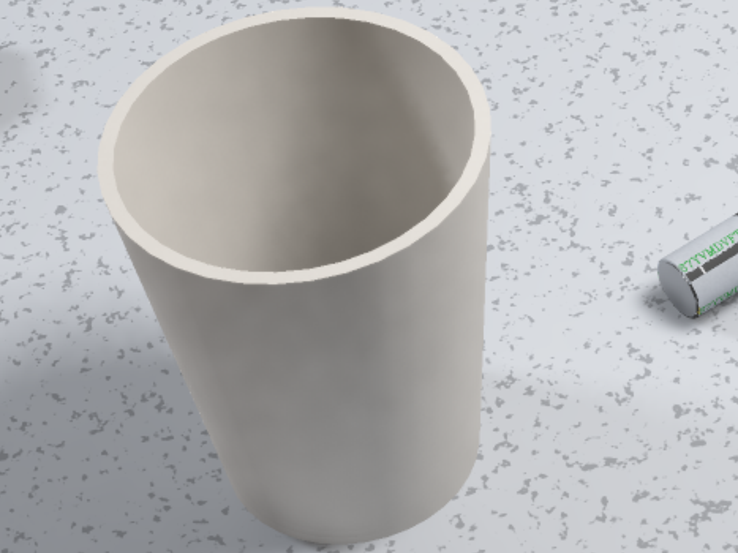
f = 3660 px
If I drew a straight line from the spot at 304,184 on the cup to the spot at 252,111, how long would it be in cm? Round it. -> 2
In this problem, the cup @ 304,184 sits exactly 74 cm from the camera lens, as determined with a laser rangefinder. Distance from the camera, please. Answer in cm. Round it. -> 74
